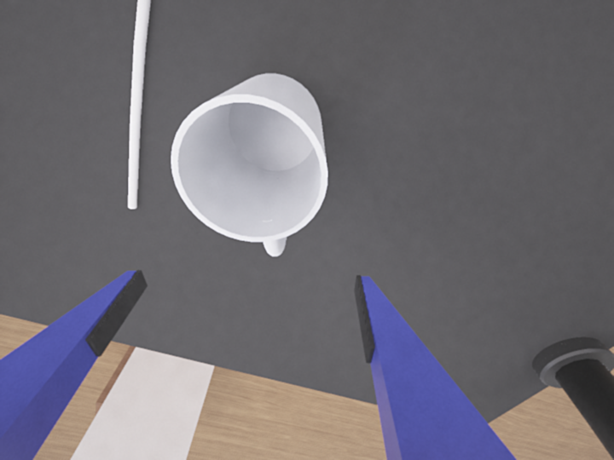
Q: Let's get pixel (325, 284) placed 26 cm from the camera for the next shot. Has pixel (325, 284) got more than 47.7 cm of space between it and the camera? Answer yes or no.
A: no
